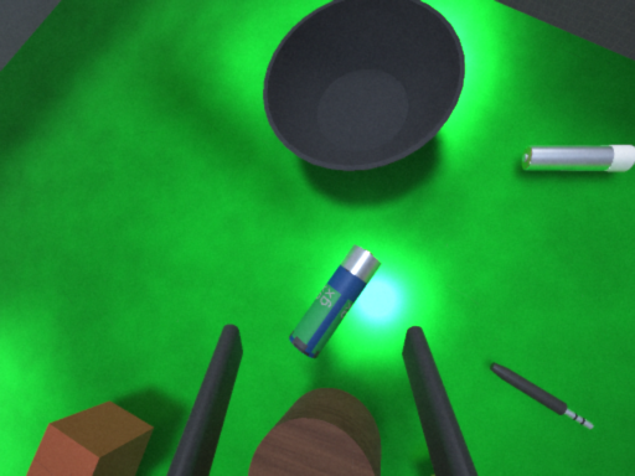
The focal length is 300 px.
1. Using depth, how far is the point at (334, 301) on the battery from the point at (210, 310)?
approx. 95 millimetres
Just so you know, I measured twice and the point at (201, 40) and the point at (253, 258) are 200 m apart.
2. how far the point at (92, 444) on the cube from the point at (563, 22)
approx. 725 millimetres
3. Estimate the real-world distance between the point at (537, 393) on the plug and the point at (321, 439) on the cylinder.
approx. 115 millimetres
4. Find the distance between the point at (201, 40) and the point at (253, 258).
Roughly 202 millimetres. The 200 m figure must have the wrong number or unit.
